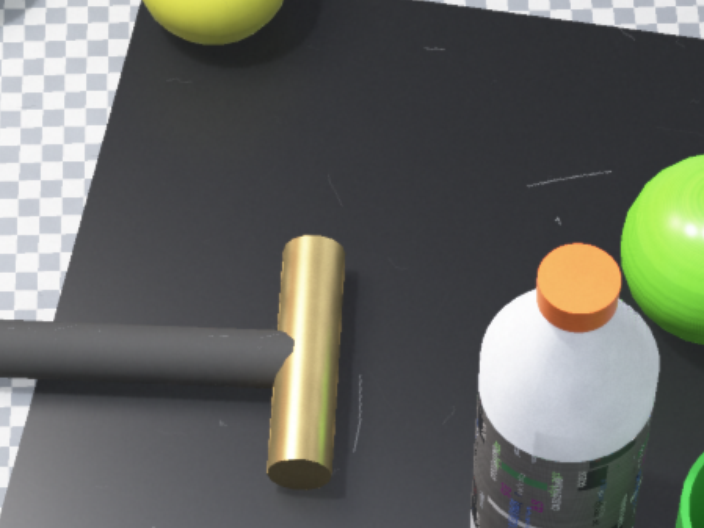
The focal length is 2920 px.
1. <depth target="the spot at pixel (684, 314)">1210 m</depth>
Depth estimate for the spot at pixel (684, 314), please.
1210 m can't be right. It looks like about 1210 mm.
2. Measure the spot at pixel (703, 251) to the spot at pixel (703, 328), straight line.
36 mm
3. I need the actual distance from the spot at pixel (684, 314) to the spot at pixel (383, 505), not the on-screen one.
148 mm
